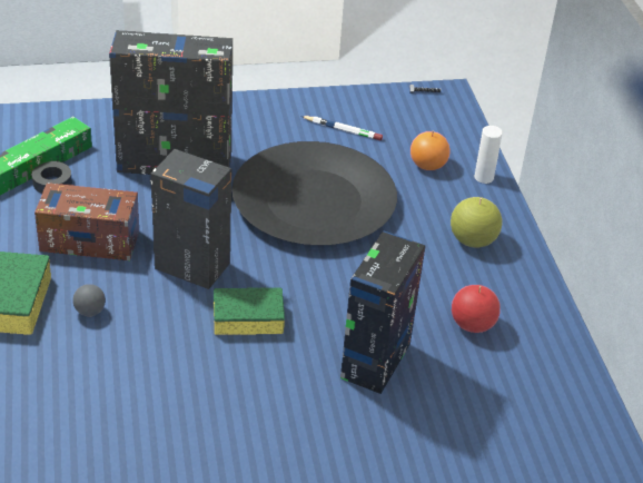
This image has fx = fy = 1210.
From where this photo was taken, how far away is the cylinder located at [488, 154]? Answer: 1.8 m
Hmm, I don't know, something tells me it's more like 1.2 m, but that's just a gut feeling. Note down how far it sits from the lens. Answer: 1.8 m
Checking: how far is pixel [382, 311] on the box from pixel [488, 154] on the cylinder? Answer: 0.5 m
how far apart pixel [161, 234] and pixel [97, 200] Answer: 0.1 m
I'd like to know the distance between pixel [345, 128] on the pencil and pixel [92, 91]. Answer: 1.8 m
